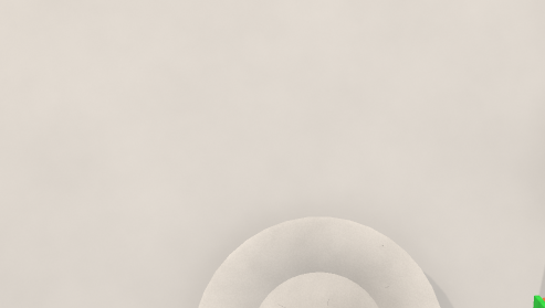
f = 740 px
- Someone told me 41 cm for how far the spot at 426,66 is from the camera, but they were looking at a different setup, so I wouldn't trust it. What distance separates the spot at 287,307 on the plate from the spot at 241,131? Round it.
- 11 cm
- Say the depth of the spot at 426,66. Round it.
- 45 cm
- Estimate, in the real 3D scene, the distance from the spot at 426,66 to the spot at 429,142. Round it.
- 5 cm
